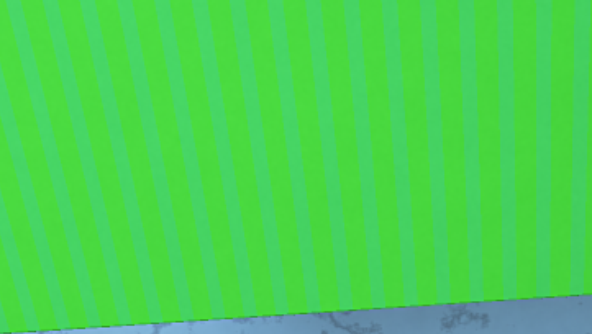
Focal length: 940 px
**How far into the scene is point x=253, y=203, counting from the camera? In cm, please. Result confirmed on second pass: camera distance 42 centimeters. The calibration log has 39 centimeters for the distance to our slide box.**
42 centimetres

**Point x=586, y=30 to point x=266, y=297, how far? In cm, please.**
18.4 centimetres

